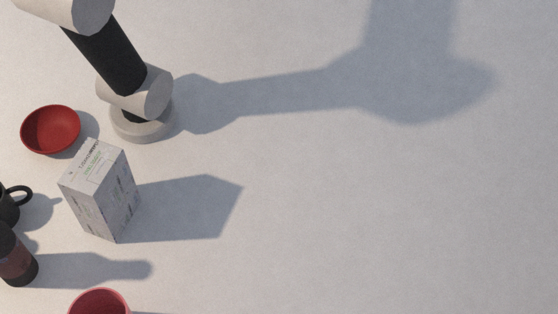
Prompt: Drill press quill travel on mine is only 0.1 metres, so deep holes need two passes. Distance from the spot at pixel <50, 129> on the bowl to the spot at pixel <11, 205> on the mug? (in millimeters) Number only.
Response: 198

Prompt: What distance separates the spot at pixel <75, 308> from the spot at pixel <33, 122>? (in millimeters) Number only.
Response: 442

